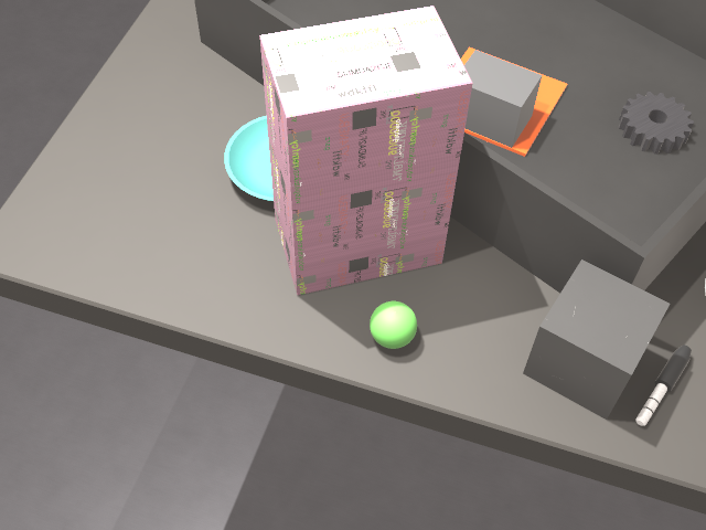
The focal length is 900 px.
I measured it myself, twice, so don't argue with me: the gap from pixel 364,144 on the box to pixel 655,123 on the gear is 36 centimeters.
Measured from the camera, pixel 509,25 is 94.9 centimeters away.
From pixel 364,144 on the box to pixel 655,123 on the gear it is 36 centimeters.
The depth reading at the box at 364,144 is 62.4 centimeters.
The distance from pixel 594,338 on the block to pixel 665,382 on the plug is 9.1 centimeters.
